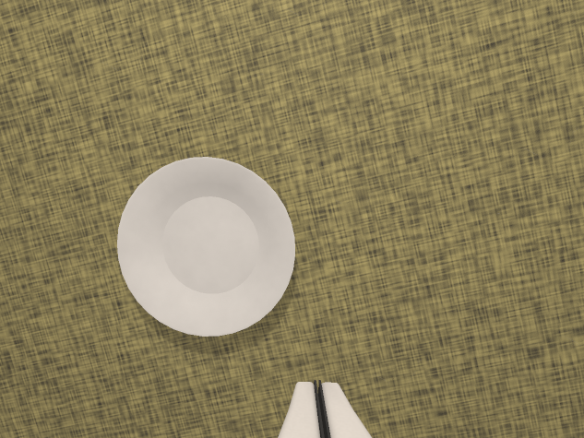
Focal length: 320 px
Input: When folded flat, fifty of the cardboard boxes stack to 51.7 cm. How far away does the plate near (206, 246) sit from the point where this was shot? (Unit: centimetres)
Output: Roughly 39.6 cm.
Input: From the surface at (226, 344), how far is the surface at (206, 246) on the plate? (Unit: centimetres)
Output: Roughly 12.7 cm.
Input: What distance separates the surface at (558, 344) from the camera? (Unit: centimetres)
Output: Roughly 38.3 cm.
